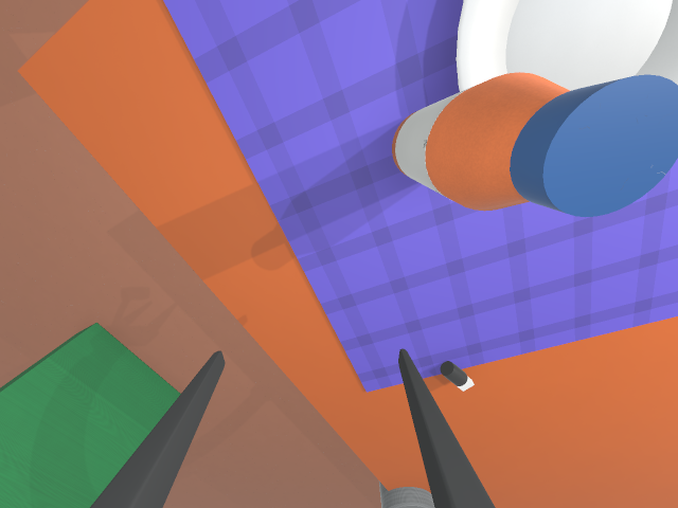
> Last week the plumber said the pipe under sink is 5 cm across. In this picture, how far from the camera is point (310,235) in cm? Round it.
roughly 22 cm
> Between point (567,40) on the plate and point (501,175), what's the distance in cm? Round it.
roughly 17 cm
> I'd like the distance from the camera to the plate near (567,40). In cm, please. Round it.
roughly 16 cm
